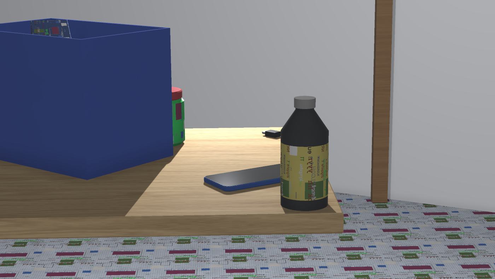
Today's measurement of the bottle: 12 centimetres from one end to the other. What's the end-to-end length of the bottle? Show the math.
True size: about 12.0 cm, as given
Answer: 12.0 cm
